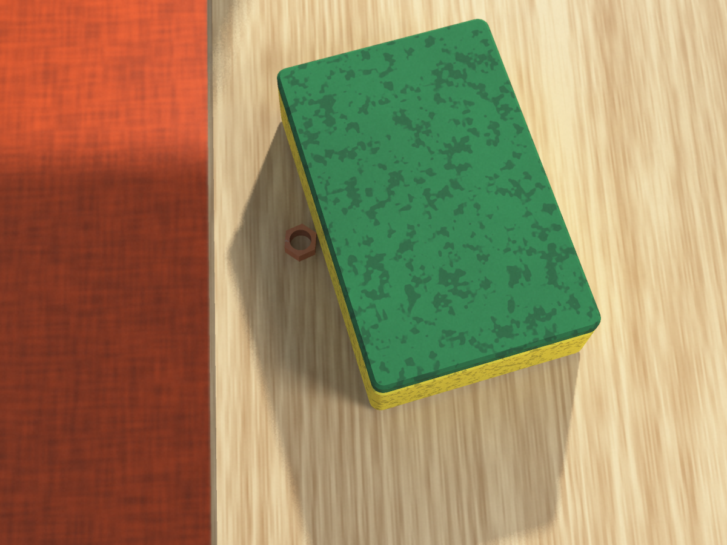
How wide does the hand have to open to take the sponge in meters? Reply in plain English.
Maybe 0.071m.
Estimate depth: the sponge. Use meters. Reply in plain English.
0.345m from the camera.
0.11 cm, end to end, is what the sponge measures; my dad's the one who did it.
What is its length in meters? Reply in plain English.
Roughly 0.108m. The 0.11 cm figure must have the wrong number or unit.
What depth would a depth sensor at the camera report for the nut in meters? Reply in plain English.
The nut sits about 0.371m away.
